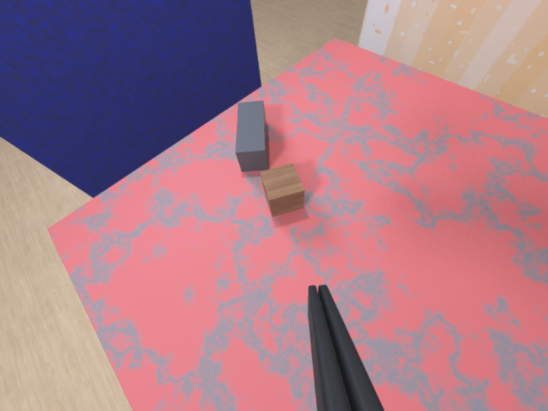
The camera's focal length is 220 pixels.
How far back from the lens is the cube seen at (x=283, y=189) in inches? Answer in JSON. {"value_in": 10.5}
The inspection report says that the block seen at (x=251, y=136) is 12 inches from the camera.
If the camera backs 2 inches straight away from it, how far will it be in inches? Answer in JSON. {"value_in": 14}
